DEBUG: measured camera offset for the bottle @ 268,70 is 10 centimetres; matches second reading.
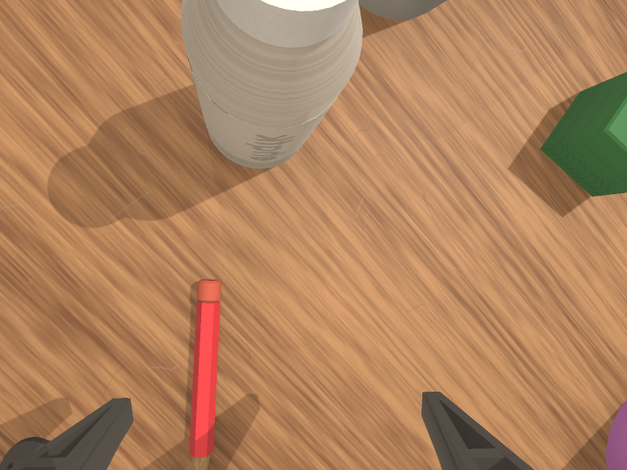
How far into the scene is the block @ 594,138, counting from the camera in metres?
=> 0.199
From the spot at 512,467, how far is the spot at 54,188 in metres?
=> 0.2
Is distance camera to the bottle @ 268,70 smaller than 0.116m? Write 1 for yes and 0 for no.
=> 1
